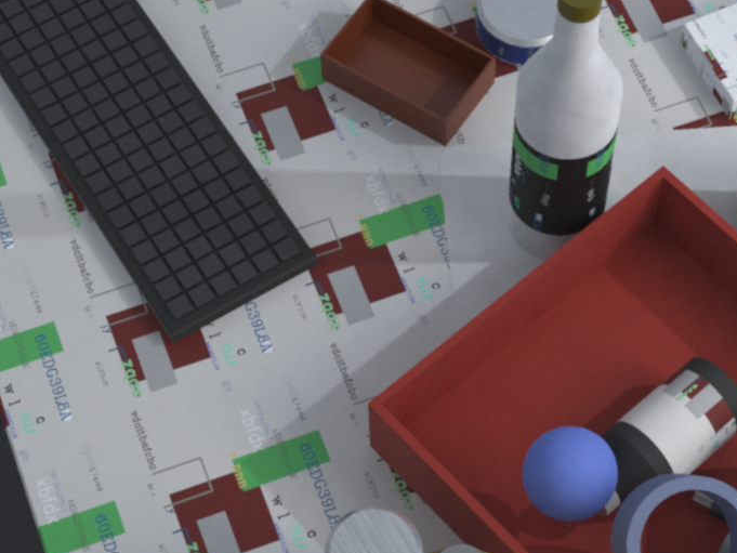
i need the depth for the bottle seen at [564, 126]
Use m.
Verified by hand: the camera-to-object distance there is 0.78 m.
0.78 m.
